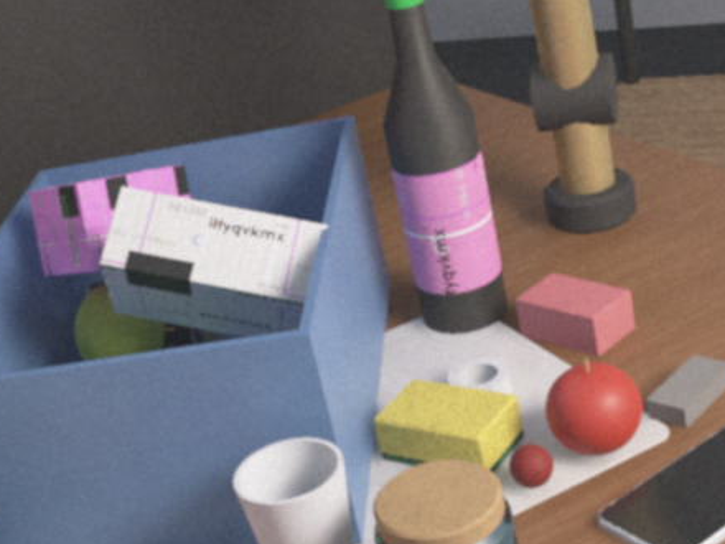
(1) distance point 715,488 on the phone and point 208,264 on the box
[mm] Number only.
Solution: 388
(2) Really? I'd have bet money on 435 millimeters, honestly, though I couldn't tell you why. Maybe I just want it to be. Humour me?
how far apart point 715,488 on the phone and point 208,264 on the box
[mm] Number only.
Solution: 388
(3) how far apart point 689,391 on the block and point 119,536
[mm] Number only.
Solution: 424
